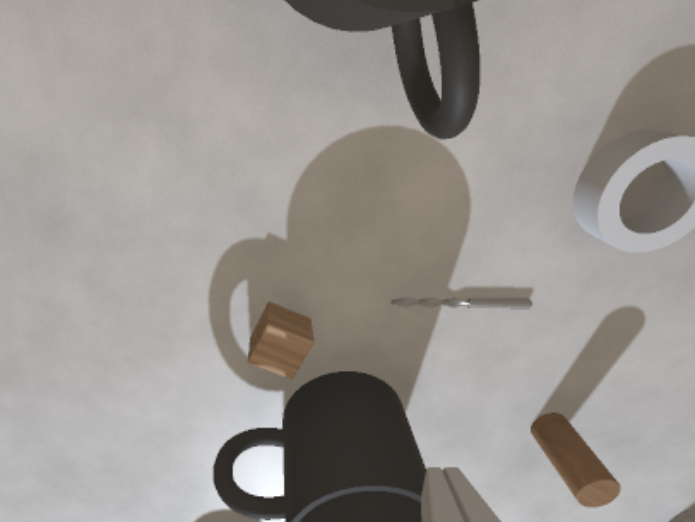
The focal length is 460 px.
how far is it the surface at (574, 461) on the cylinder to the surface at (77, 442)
28.7 cm
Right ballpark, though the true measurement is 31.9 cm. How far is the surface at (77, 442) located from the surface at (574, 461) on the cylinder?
31.9 cm
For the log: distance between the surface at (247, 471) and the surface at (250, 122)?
23.6 cm
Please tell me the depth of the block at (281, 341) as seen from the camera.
24 cm
